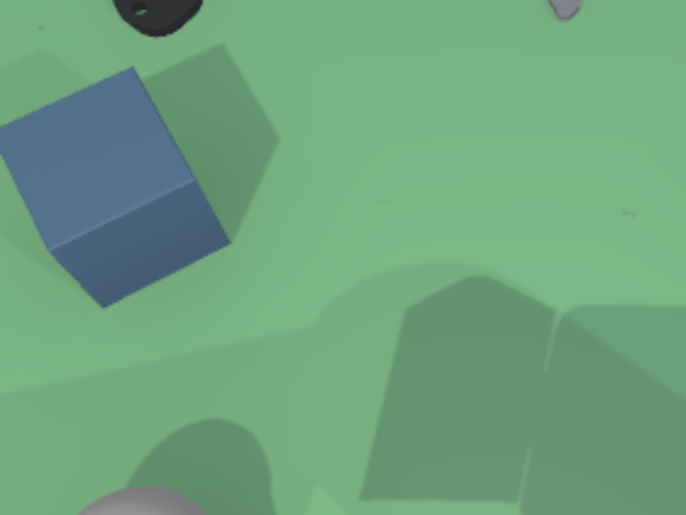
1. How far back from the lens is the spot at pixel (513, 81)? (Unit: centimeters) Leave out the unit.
24.8
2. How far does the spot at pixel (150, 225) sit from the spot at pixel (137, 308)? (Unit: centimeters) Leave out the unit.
2.6
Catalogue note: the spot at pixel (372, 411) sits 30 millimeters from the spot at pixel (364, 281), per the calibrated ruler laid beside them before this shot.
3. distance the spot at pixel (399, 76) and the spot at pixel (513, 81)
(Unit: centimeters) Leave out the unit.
2.8
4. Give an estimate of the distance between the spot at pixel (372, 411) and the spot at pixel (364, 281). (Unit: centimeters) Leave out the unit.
3
